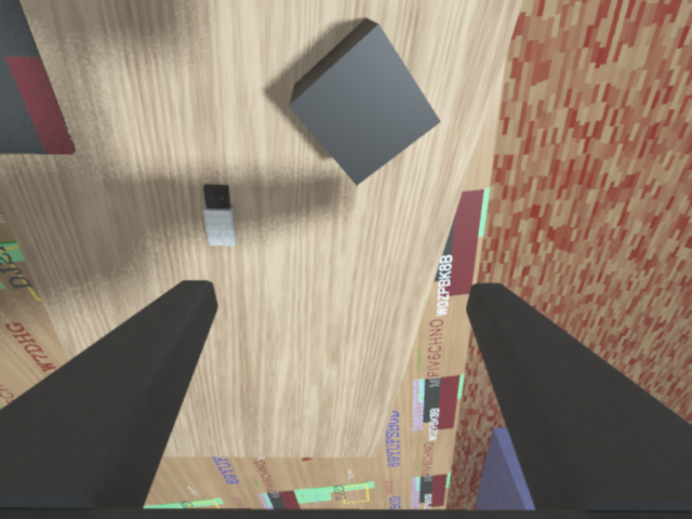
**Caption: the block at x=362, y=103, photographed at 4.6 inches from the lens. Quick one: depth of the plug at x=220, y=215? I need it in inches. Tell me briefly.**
That's 6.5 inches.

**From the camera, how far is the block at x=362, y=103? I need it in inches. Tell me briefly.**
Depth: 4.6 inches.

